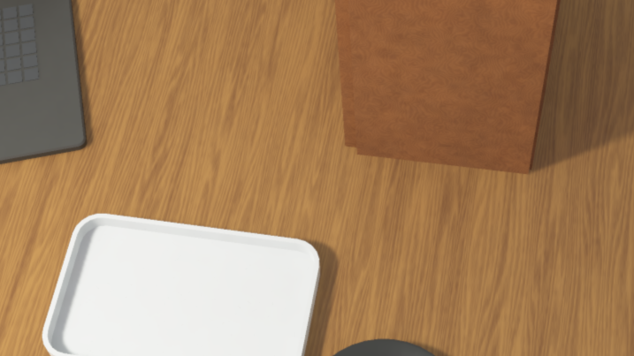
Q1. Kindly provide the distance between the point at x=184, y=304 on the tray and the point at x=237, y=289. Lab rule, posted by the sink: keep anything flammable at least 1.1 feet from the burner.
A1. 0.2 feet

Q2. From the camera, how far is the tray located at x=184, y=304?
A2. 4.6 feet

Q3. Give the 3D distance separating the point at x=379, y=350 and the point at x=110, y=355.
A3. 0.9 feet

